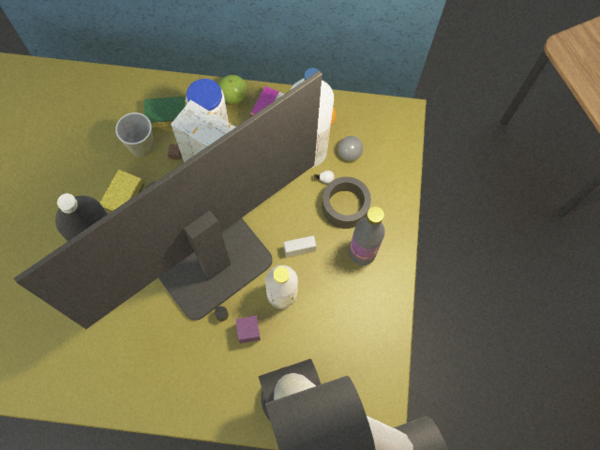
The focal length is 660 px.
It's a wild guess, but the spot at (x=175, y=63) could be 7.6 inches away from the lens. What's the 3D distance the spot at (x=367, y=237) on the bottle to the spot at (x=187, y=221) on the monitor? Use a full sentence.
The Euclidean distance from the spot at (x=367, y=237) on the bottle to the spot at (x=187, y=221) on the monitor measures 13.9 inches.

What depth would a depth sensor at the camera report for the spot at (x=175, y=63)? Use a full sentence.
The spot at (x=175, y=63) has a depth from the camera of 73.9 inches.

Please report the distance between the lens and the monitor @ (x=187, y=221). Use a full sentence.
The distance between the lens and the monitor @ (x=187, y=221) is 44.7 inches.

